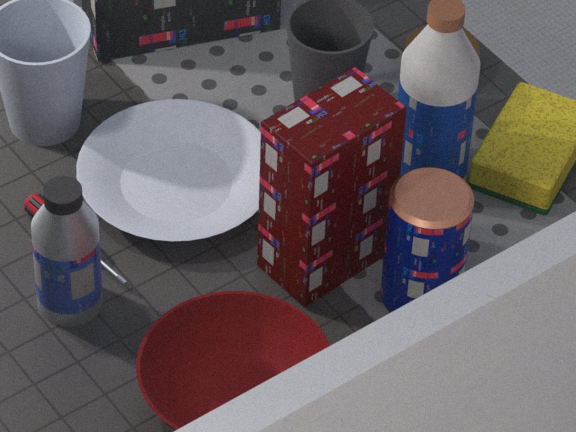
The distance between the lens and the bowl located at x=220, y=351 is 66.9 inches.
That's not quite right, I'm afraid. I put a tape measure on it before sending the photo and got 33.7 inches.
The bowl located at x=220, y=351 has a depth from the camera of 33.7 inches.
